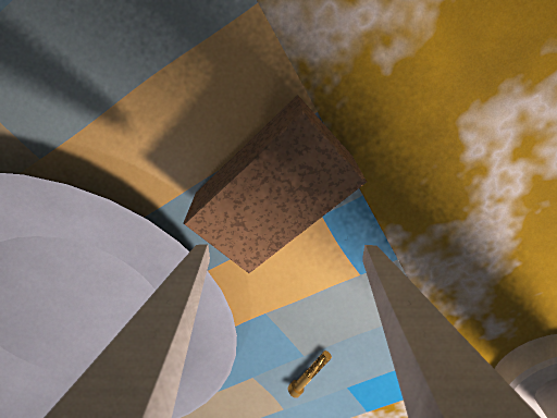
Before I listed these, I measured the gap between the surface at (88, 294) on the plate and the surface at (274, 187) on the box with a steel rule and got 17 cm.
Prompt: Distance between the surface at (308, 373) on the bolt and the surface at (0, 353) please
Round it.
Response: Roughly 25 cm

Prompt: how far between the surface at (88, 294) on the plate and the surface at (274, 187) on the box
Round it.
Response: 17 cm

